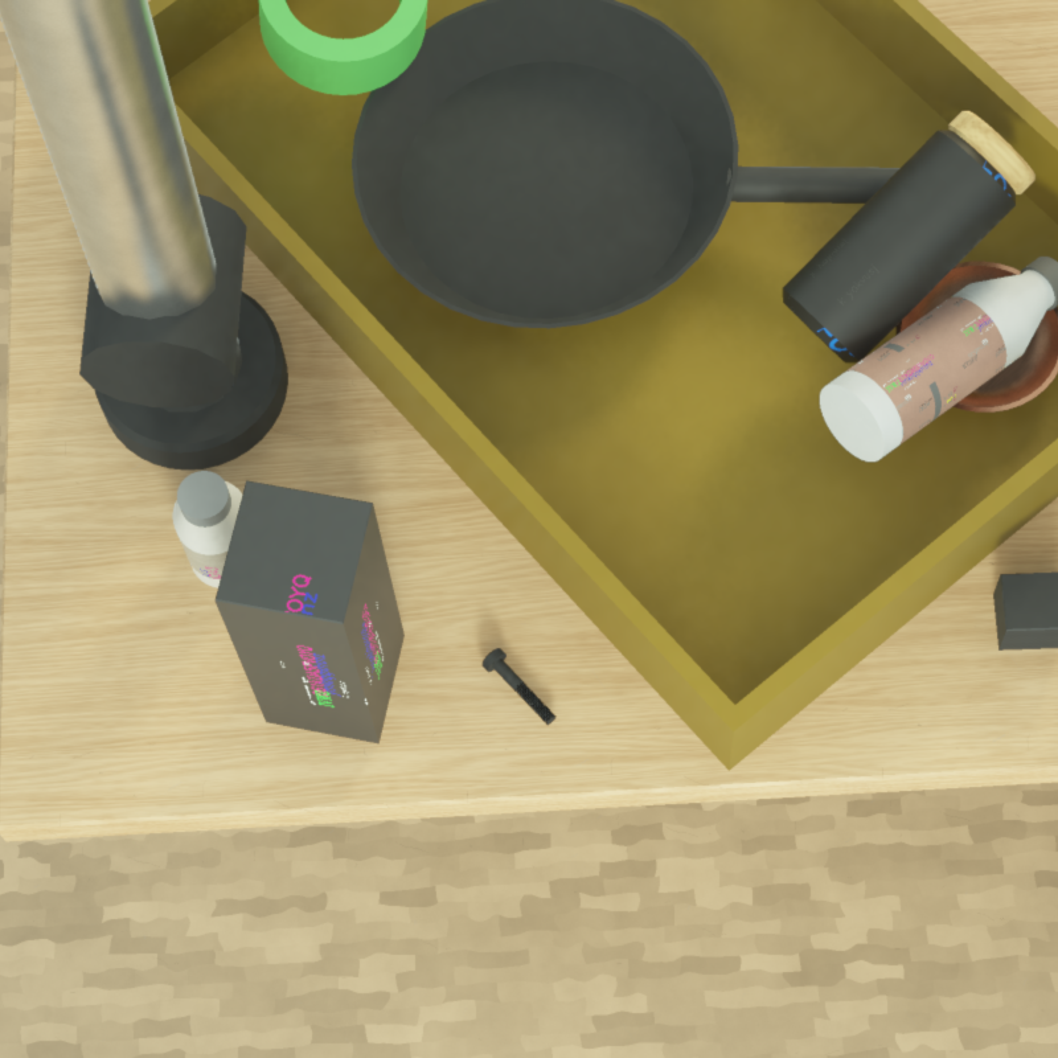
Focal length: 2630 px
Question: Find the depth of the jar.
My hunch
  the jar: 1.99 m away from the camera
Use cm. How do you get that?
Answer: Actual span ≈ 6.1 cm
Edge pixels: (871, 199), (946, 273)
Span in pixels = √((946 - 871)² + (273 - 199)²) = 105 px
Distance = focal length × actual span / span in pixels = 2630 × 6.1 / 105 = 152.8 cm
